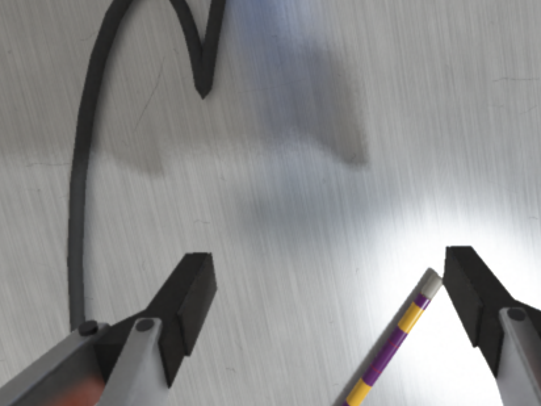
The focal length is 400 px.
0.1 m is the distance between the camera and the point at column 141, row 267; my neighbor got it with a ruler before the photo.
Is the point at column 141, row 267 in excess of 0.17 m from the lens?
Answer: No
